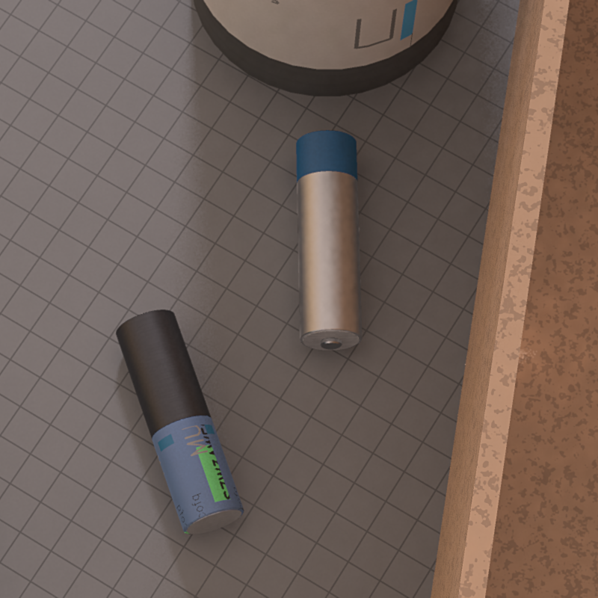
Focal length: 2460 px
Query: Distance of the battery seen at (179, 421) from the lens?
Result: about 548 mm
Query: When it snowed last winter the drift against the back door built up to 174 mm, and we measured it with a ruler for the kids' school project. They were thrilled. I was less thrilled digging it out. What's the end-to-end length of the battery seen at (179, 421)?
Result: about 52 mm
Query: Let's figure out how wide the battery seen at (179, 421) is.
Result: about 14 mm
